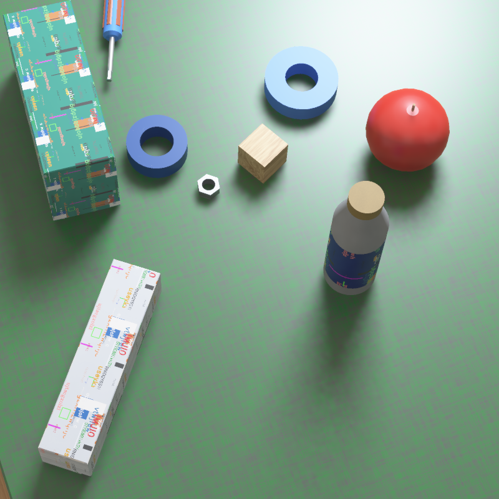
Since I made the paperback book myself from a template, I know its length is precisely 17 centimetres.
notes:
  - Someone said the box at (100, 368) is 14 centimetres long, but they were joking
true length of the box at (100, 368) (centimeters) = 18.7
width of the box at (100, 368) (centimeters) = 4.9
